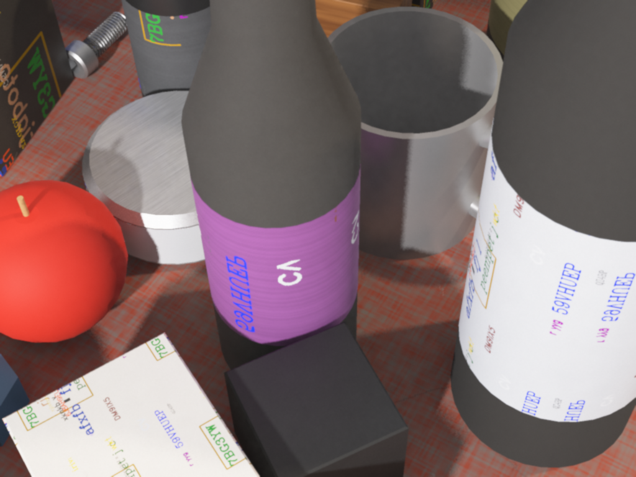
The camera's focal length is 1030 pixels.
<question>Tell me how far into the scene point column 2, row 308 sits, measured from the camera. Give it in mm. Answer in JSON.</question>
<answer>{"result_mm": 413}</answer>
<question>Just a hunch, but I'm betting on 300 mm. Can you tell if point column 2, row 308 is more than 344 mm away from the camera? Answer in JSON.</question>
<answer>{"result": true}</answer>
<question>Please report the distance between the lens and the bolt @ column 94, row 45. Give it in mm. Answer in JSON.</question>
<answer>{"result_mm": 550}</answer>
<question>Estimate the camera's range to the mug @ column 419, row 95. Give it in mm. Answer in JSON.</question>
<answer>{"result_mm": 499}</answer>
